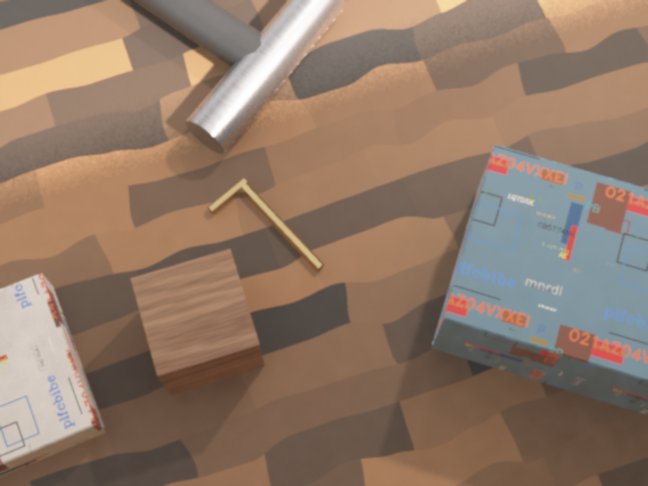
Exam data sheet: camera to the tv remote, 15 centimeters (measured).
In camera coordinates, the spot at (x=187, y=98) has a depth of 62 centimeters.
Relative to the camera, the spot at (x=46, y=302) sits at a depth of 55 centimeters.
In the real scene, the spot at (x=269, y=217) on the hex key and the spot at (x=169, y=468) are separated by 14 centimeters, point to point.
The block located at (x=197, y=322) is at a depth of 53 centimeters.
